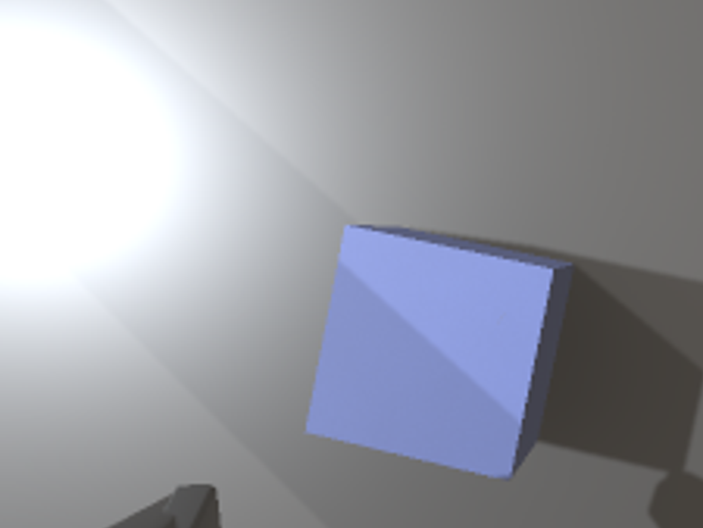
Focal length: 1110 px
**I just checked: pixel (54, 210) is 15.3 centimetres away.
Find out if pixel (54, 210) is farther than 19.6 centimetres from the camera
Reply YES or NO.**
NO

